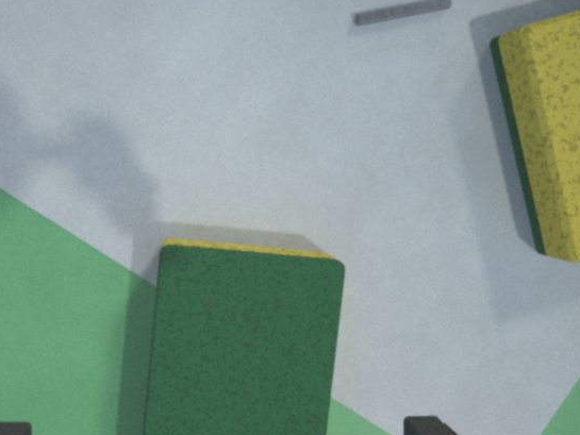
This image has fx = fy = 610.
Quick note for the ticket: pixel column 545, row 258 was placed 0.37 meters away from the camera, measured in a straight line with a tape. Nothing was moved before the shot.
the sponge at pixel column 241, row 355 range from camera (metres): 0.31
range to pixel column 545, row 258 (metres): 0.37
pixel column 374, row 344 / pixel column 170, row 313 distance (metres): 0.12
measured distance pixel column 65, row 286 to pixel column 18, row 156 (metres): 0.07
